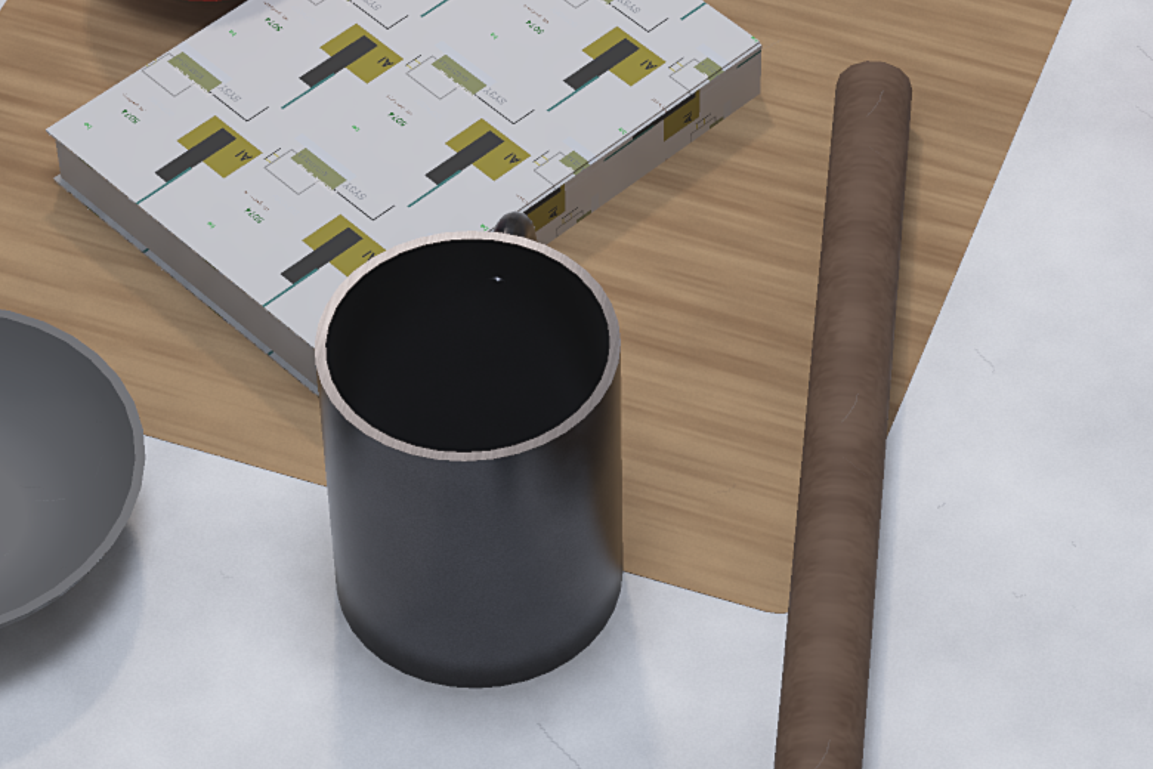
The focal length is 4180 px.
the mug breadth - 83 millimeters
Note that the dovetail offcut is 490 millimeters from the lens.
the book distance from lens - 1336 millimeters
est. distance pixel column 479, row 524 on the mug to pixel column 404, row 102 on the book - 223 millimeters
